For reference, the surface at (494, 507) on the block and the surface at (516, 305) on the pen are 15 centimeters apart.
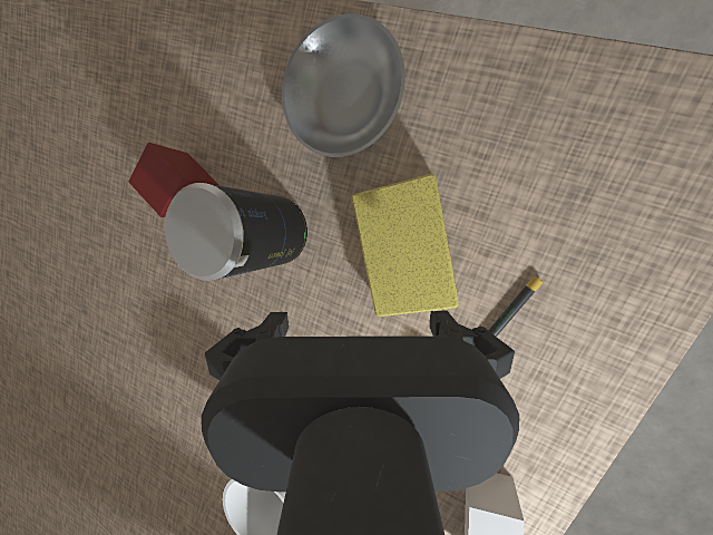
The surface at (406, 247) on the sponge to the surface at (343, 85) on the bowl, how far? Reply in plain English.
14.4 centimeters
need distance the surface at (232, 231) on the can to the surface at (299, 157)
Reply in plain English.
11.4 centimeters
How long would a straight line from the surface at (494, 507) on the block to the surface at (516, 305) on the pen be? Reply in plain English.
Based on your figure, 15 centimeters.
